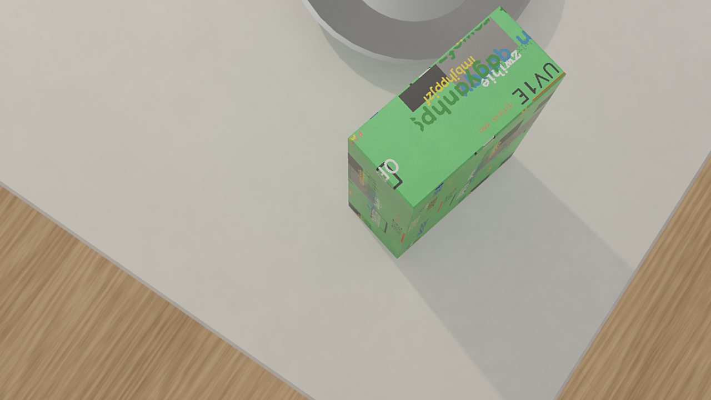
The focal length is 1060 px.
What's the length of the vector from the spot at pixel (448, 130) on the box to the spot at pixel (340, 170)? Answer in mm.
about 170 mm
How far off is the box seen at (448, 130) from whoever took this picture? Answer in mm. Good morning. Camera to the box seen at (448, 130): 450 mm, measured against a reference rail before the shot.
450 mm
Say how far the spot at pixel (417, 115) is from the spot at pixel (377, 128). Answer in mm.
about 18 mm
